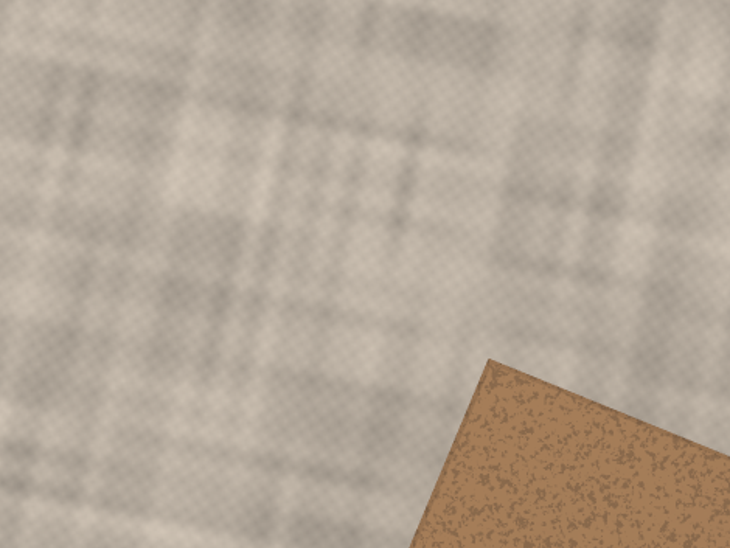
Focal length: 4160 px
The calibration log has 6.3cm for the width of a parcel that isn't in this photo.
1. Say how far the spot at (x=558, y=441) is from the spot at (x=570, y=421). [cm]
Straight line: 0.3cm.
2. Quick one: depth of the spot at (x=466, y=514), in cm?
Around 58cm.
